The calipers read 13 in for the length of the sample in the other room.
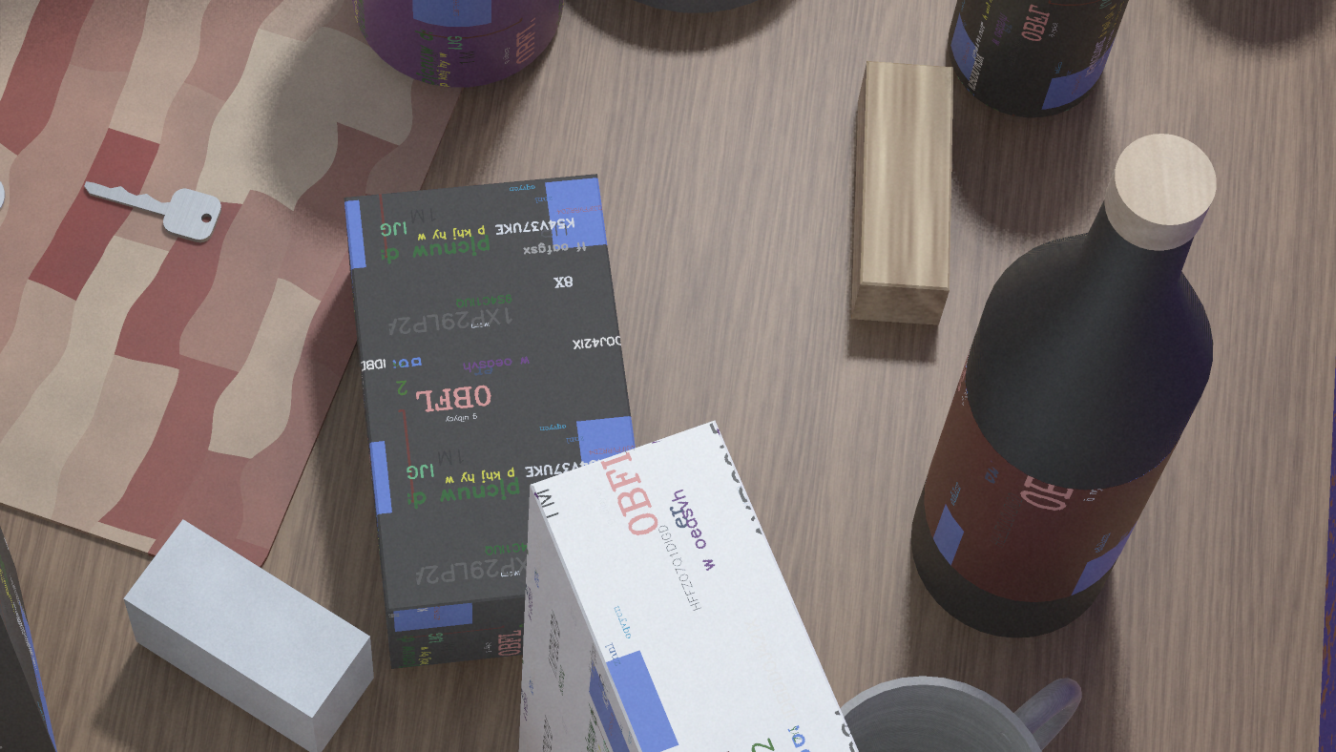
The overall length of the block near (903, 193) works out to 4 in.
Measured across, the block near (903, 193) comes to 1.4 in.
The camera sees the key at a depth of 49.7 in.
